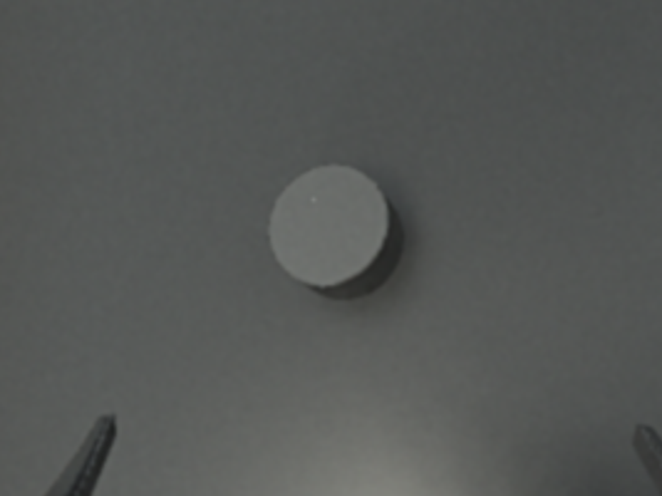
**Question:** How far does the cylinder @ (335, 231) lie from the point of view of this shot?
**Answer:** Somewhere near 28.2 centimetres.

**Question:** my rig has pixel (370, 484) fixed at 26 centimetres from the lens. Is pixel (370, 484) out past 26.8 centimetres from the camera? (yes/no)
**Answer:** No.

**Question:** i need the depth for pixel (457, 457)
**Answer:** It's 25.4 centimetres away.

